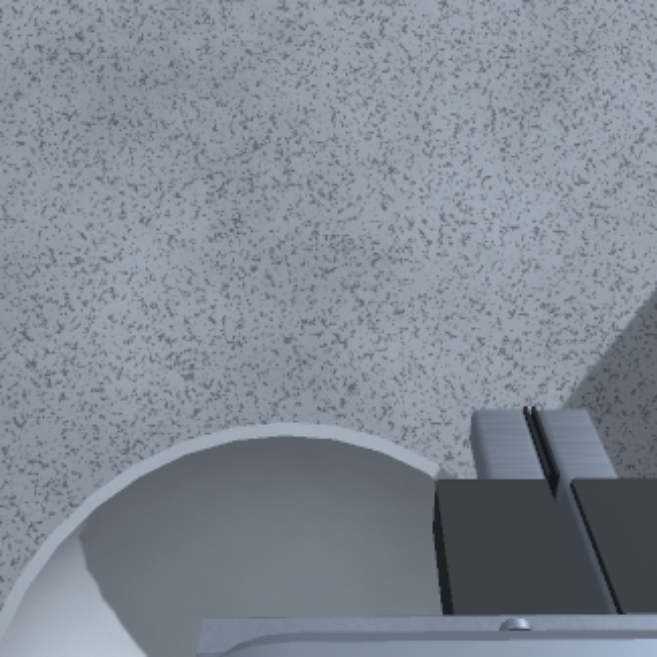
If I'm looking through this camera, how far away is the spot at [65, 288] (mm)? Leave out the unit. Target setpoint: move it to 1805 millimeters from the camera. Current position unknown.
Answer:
198
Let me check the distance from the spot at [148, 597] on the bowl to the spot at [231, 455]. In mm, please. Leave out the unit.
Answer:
53
